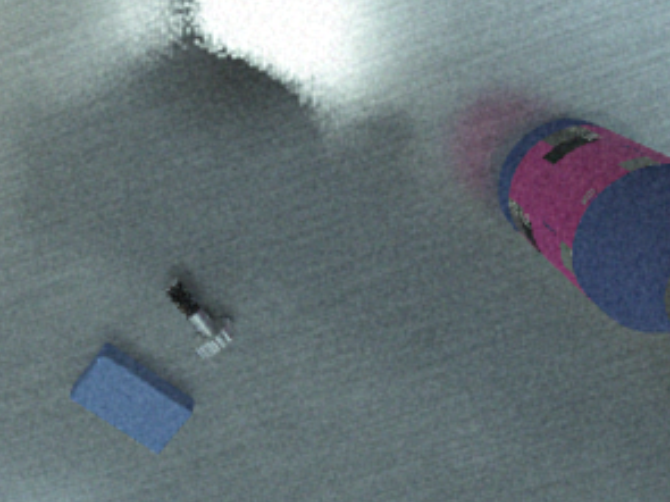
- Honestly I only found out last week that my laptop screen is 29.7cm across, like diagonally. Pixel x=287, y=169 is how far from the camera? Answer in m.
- 0.339 m.
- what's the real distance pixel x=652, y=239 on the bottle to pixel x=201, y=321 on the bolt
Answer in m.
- 0.17 m.
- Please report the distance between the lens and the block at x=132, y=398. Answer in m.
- 0.347 m.
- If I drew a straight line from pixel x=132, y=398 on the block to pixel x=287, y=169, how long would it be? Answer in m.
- 0.113 m.
